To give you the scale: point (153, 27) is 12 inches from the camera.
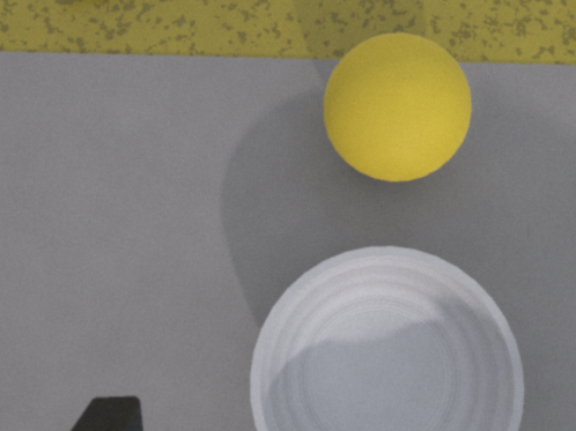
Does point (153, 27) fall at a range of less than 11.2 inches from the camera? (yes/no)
no
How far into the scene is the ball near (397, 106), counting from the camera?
9.3 inches
